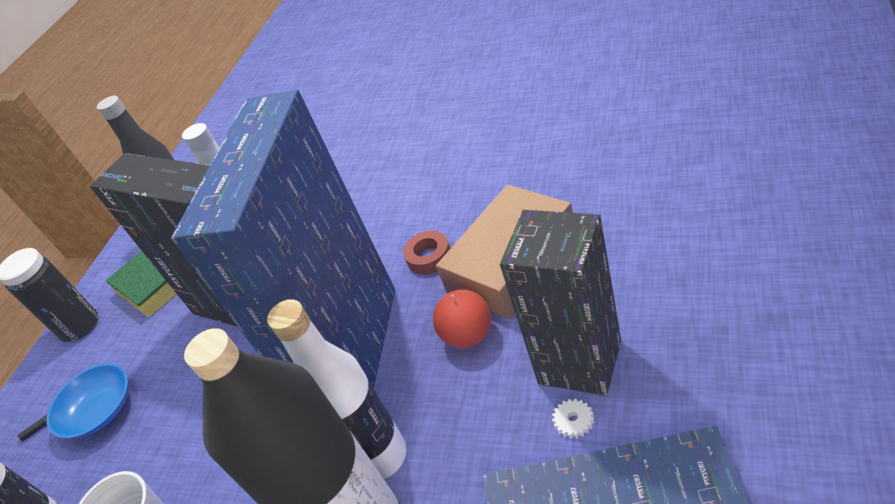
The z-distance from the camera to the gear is 69.4 cm.
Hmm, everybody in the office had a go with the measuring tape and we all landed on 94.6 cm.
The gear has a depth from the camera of 94.6 cm.
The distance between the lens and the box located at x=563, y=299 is 85 cm.
